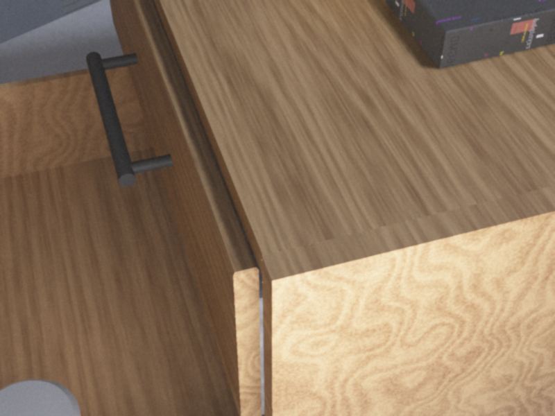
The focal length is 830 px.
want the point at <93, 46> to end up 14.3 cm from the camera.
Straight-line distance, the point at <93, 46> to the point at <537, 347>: 71.3 cm.
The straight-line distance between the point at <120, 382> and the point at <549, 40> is 41.2 cm.
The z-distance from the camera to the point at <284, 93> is 43.8 cm.
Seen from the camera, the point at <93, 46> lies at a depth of 100.9 cm.
